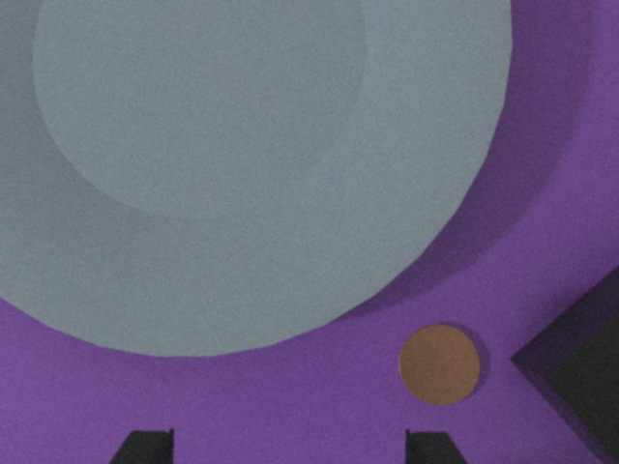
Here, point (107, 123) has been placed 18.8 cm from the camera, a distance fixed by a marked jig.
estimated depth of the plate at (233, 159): 18.4 cm.
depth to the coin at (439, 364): 17.6 cm.
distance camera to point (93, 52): 19 cm.
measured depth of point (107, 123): 18.8 cm.
